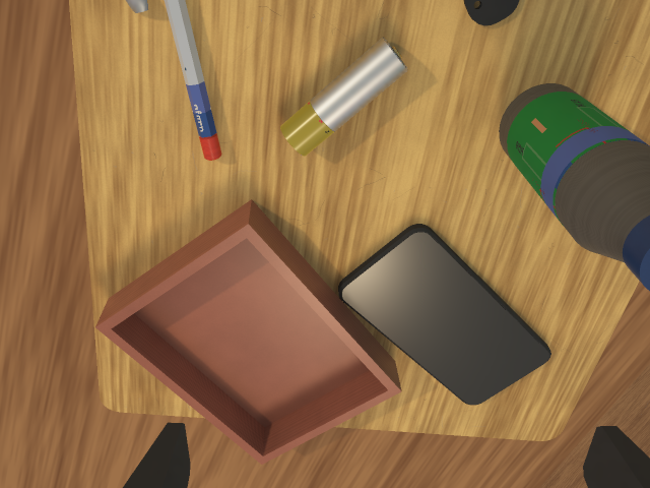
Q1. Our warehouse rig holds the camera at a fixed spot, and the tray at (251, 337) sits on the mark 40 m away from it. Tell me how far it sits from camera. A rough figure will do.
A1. That 40 m doesn't fit this picture. I'd estimate 40 centimeters.

